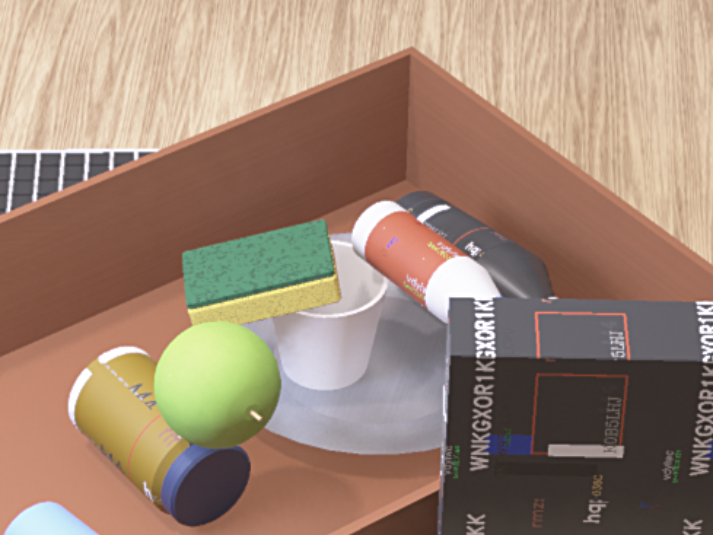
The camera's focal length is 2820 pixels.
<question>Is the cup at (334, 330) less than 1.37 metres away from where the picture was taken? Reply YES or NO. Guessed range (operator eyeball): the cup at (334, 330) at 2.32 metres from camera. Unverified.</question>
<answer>NO.</answer>
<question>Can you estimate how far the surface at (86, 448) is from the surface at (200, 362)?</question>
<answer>0.19 metres.</answer>
